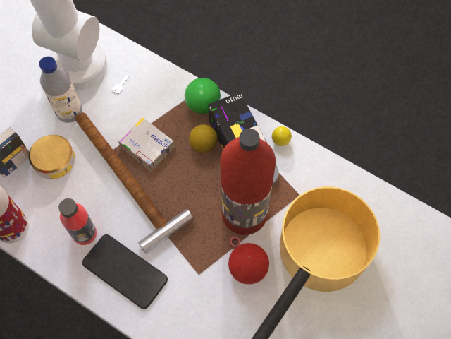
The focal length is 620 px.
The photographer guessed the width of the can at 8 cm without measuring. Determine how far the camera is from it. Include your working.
Actual span ≈ 8.3 cm
Endpoints: (32, 166), (71, 146)
Span in the image = √((71 - 32)² + (166 - 146)²) = 44 px
Depth = focal length · actual span / span in the image = 620 · 8.3 / 44 = 117.0 cm
